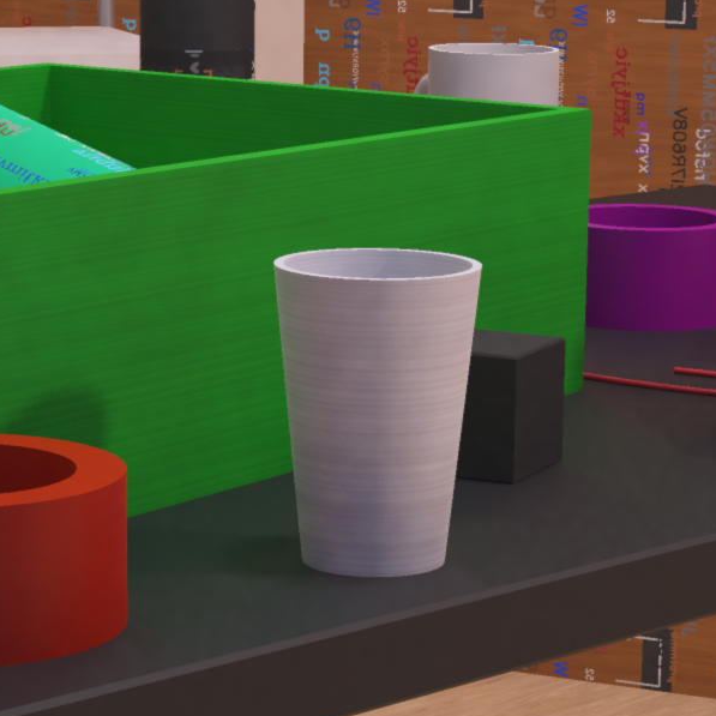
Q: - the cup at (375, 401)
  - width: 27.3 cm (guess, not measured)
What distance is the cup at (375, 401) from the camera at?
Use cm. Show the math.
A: Physical size ≈ 5.7 cm
Endpoints: (288, 412), (462, 412)
Size in pixels = 462 − 288 = 174 px
Focal length ≈ 3150 px
Depth = focal length × physical size / size in pixels = 3150 × 5.7 / 174 = 103.2 cm
